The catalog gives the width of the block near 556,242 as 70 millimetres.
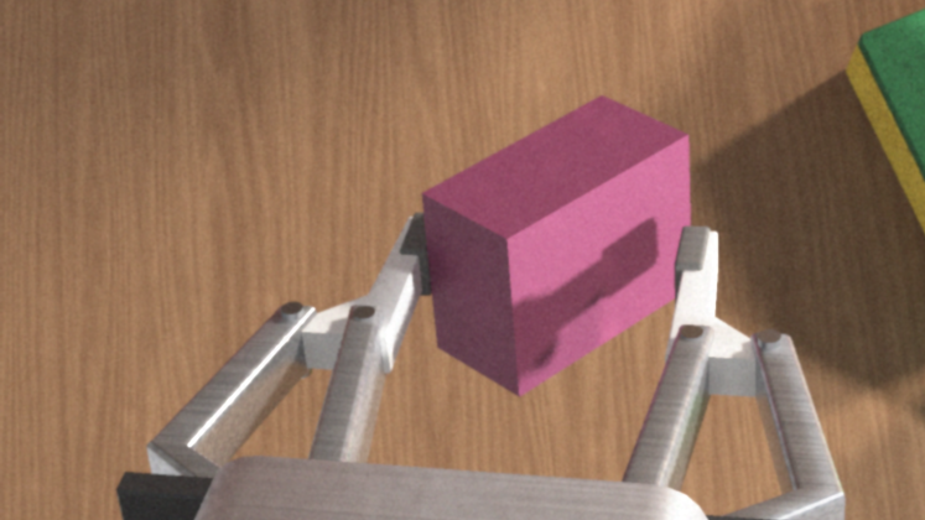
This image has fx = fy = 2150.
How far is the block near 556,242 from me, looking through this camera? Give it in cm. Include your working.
Actual size: about 7.0 cm (as stated)
Endpoints: (434, 314), (689, 175)
Apparent size = sqrt((689 - 434)^2 + (314 - 175)^2) = 290 px
Depth = focal length * actual size / apparent size = 2150 * 7.0 / 290 = 51.9 cm
